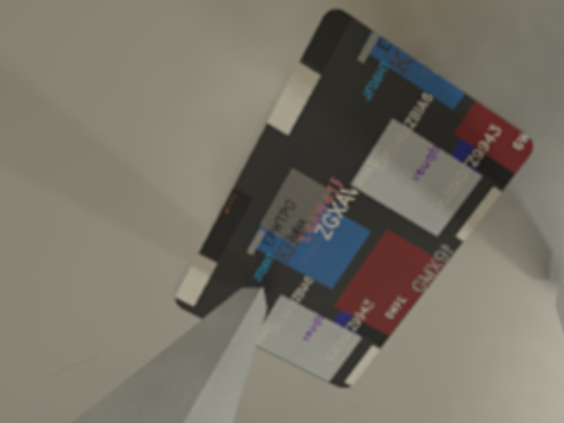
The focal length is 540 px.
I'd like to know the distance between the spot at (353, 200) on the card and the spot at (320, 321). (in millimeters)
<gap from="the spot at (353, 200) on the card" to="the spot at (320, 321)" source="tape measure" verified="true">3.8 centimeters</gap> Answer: 38 mm
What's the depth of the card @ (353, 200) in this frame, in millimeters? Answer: Approximately 135 mm
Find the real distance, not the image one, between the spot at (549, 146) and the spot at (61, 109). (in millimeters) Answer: Approximately 117 mm
